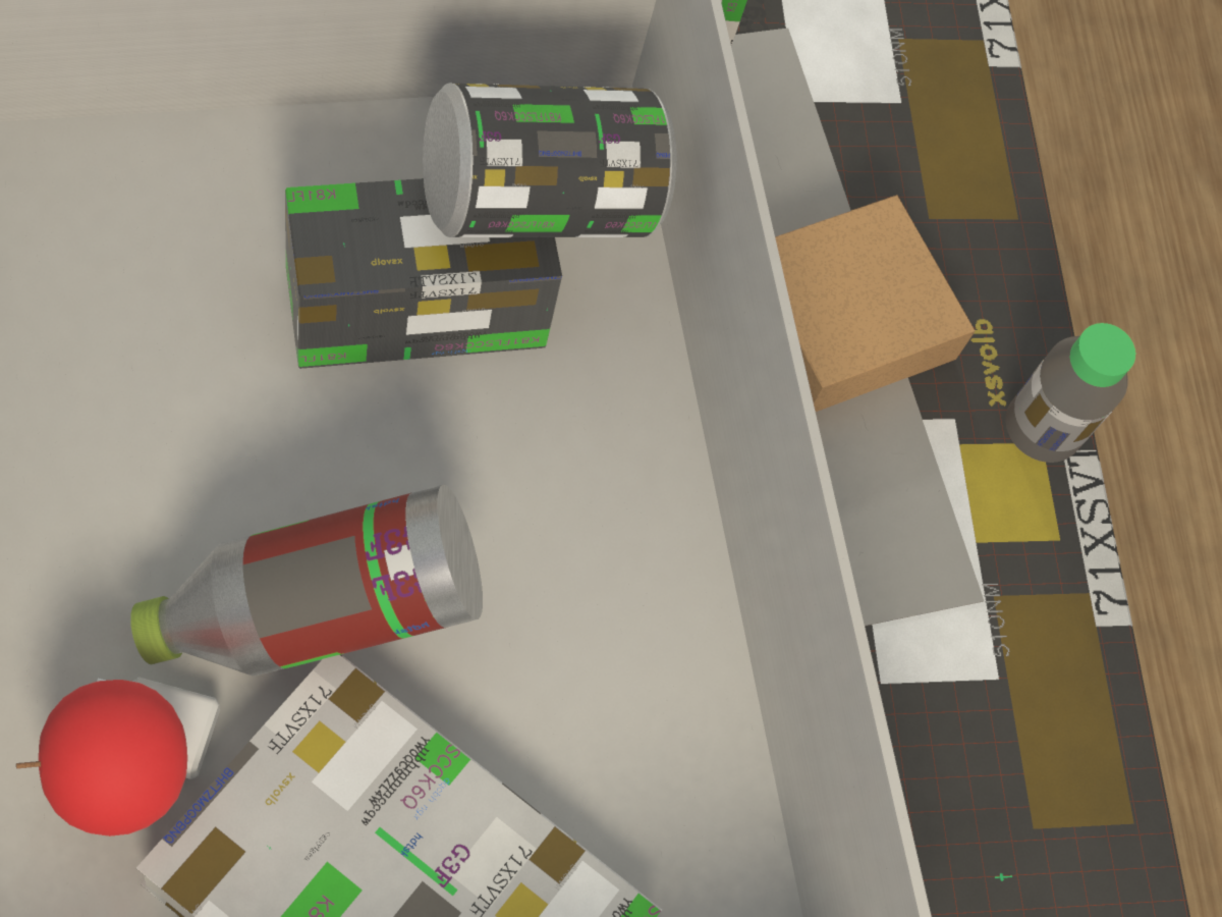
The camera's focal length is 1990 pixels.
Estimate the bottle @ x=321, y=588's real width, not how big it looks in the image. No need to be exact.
roughly 0.06 metres

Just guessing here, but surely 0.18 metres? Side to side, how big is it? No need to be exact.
roughly 0.06 metres

